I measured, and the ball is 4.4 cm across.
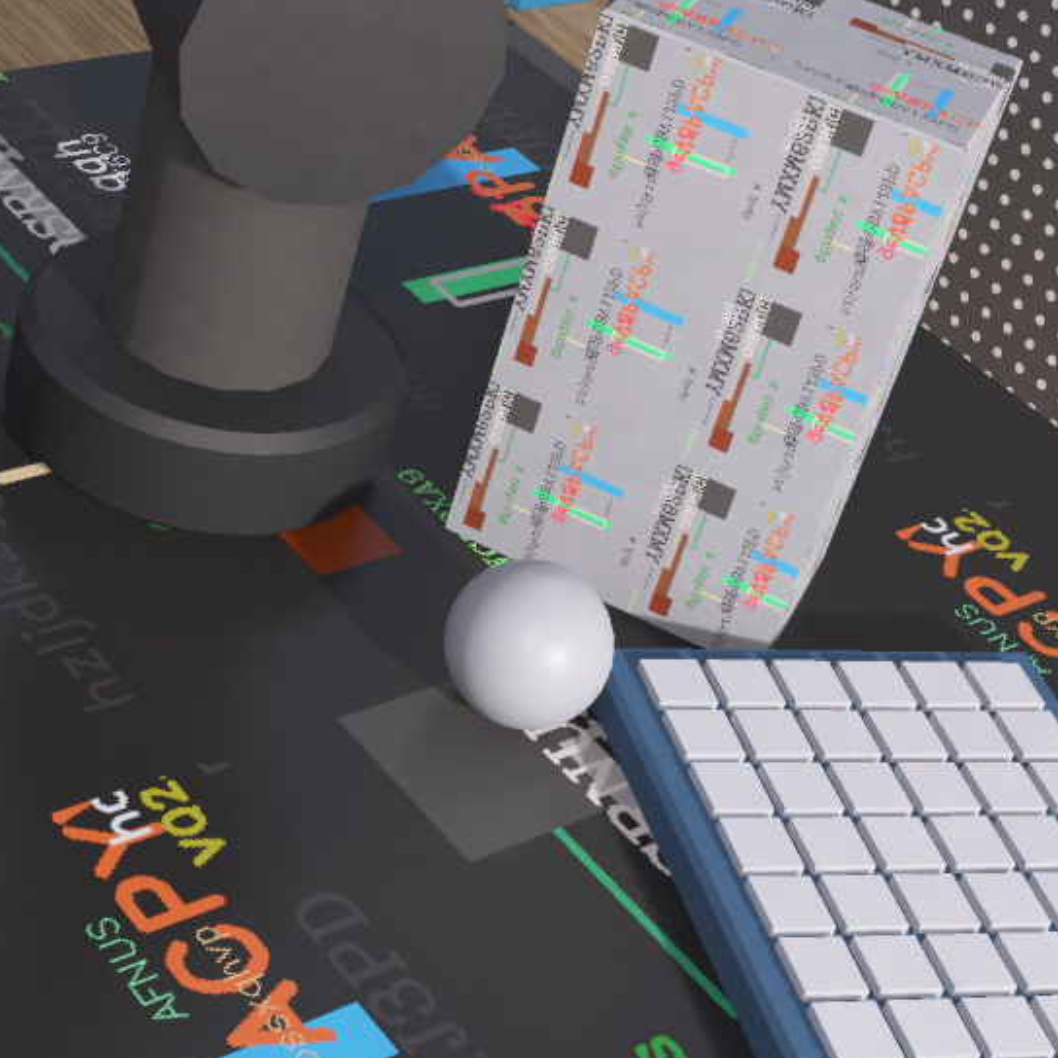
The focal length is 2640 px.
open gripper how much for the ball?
4.4 cm.
